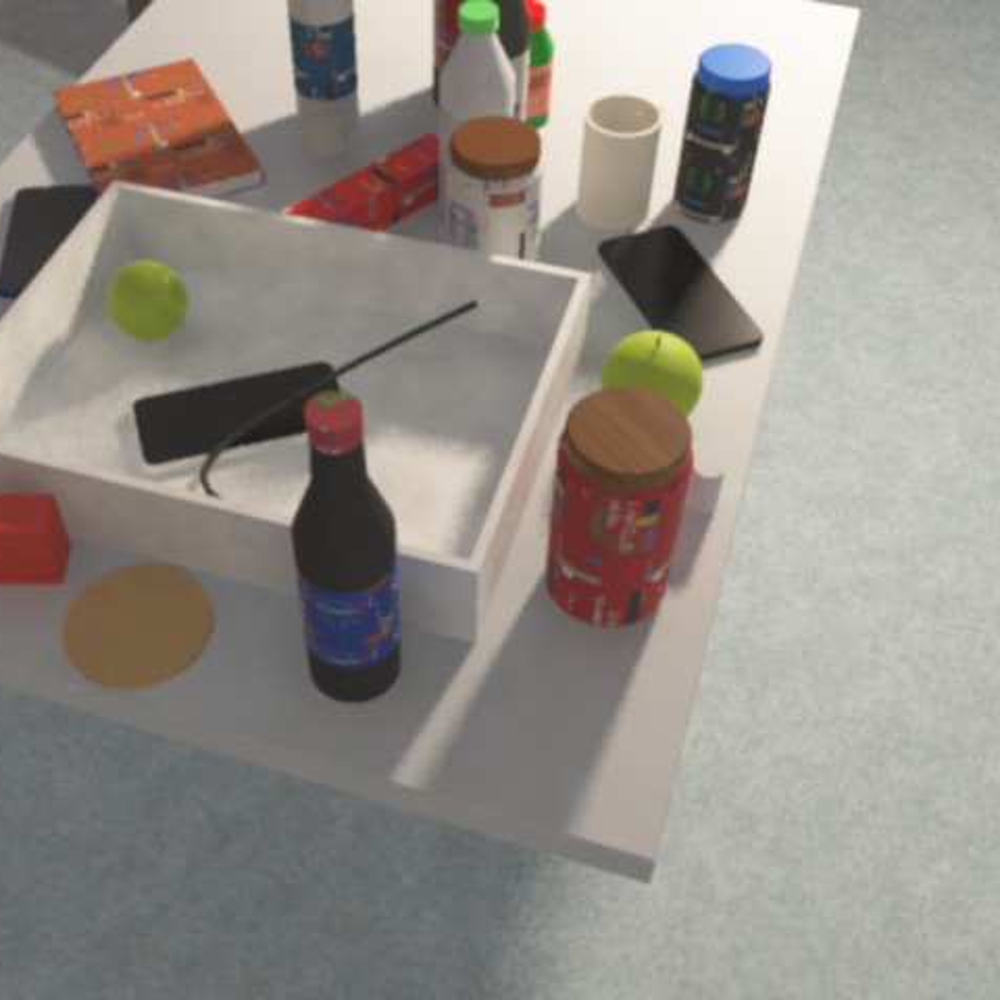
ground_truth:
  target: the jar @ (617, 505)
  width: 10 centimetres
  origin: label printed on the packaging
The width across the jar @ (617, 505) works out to 10 centimetres.
